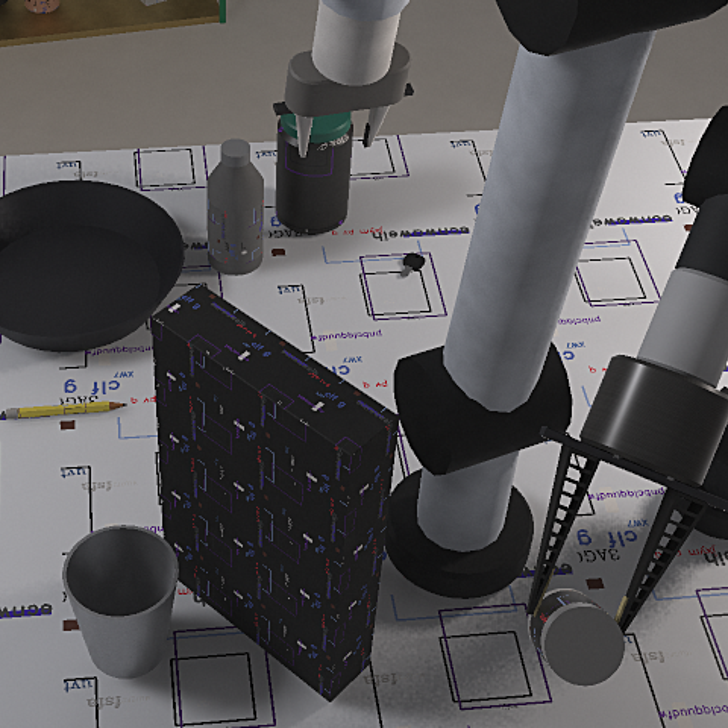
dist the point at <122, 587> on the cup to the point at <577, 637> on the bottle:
49.8 centimetres
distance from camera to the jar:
155.4 centimetres
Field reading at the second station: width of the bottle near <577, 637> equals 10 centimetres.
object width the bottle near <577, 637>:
10 centimetres
